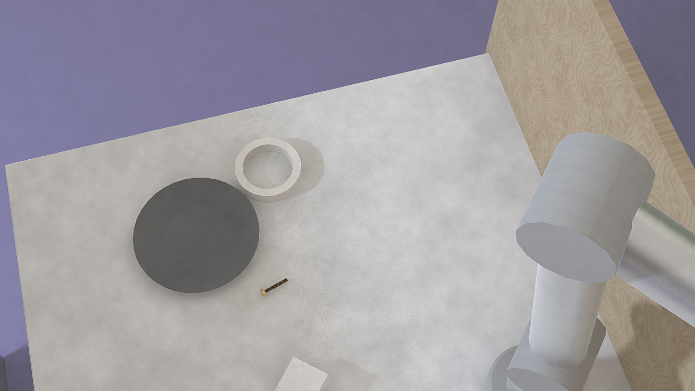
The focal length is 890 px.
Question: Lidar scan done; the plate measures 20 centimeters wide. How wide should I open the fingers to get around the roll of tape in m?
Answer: 0.11

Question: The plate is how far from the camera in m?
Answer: 1.44

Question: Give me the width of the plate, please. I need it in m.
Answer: 0.2

